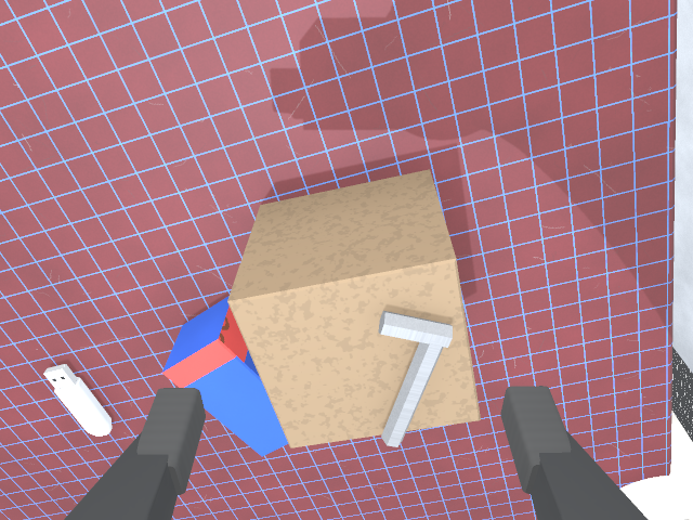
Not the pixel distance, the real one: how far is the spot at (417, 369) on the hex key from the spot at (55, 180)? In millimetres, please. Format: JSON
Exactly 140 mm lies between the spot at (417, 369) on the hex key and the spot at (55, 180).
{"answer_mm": 140}
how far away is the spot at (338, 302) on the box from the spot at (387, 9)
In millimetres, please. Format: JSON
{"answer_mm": 87}
